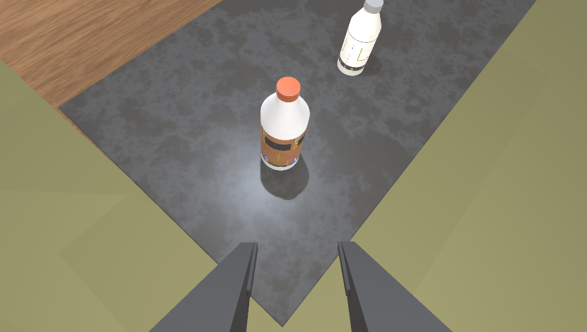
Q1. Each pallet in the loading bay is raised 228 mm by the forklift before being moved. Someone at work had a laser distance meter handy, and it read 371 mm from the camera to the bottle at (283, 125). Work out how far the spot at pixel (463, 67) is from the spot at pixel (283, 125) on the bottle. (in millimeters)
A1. 445 mm

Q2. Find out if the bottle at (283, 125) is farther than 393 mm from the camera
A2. No

